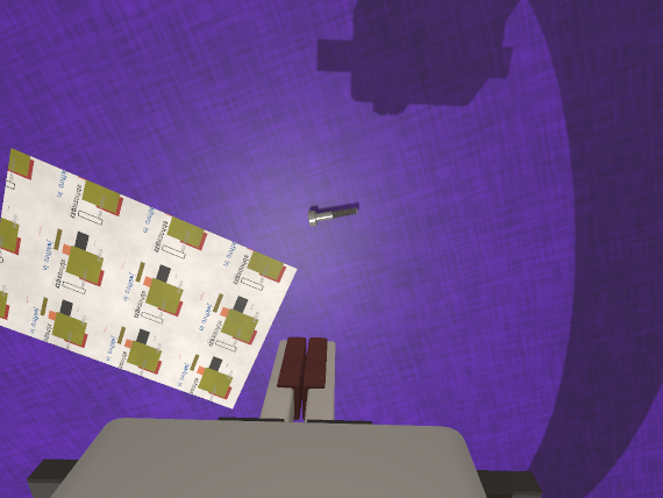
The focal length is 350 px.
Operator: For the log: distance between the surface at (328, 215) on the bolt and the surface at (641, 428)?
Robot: 47.6 cm
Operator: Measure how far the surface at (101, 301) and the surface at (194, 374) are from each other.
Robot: 13.3 cm
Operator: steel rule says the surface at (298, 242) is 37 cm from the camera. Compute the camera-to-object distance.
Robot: 37 cm
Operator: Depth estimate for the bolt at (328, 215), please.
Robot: 34.6 cm
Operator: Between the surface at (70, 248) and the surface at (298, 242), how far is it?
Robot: 24.7 cm
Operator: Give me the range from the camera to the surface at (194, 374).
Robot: 43.6 cm
